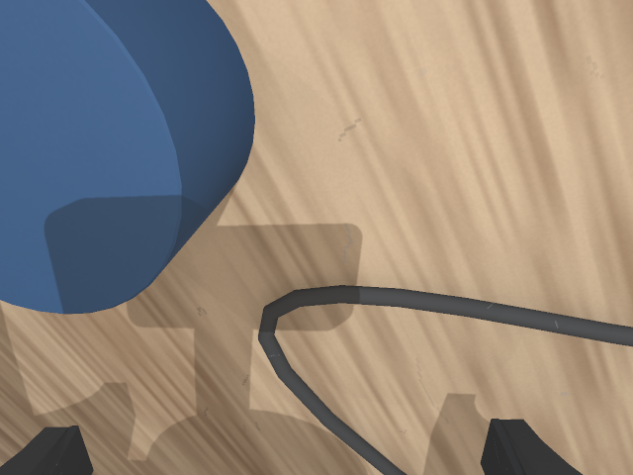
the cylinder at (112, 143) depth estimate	6.3 cm
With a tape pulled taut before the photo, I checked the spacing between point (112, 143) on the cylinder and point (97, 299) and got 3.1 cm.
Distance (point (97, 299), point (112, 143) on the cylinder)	3.1 cm
